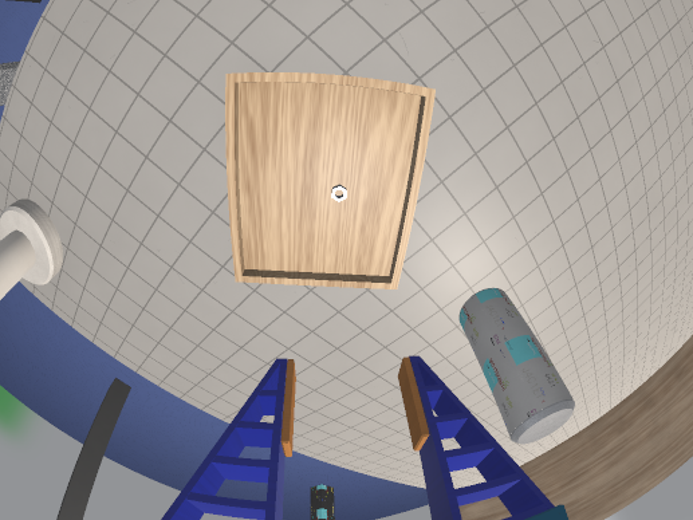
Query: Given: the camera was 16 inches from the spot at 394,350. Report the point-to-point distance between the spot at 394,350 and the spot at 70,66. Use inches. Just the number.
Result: 20.7
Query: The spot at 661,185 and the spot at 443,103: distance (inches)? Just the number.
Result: 16.1
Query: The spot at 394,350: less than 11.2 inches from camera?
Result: No.
